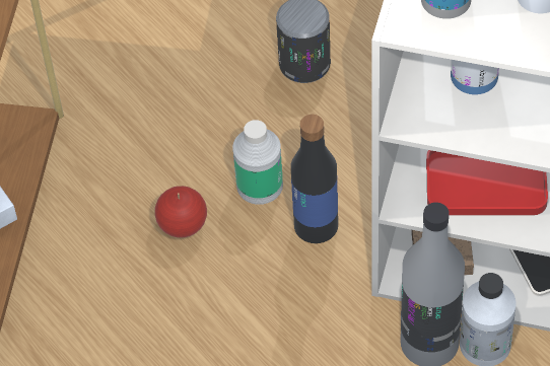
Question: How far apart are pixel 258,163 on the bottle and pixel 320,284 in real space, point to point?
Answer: 0.18m

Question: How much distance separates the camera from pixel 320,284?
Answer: It's roughly 2.53m from the lens.

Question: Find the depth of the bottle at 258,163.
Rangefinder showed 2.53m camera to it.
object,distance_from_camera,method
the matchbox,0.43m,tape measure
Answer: 2.53m, as you mentioned.

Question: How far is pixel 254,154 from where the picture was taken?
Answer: 2.53m.

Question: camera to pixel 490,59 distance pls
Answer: The depth is 2.06m.

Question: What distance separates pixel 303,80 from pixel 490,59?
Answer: 0.68m

